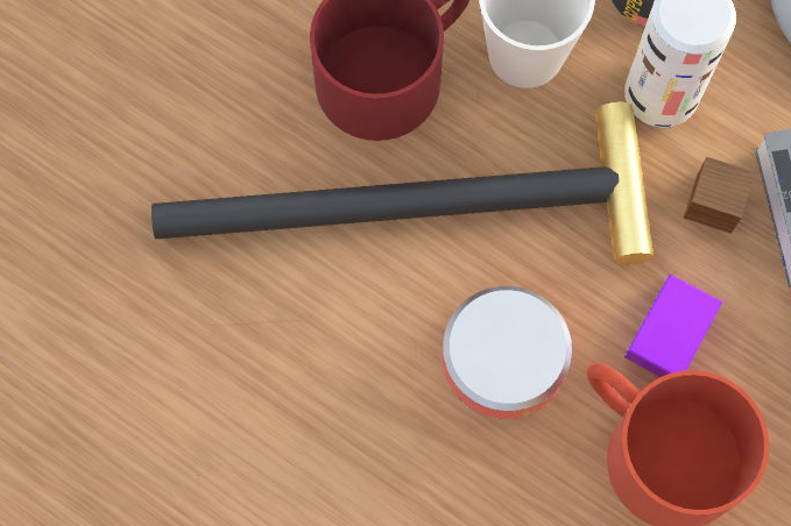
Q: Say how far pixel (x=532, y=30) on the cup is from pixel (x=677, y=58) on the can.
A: 0.158 metres
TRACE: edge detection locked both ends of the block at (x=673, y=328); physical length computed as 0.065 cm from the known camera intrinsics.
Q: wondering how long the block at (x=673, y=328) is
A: It looks closer to 0.065 metres, so I'd double-check that 0.065 cm.
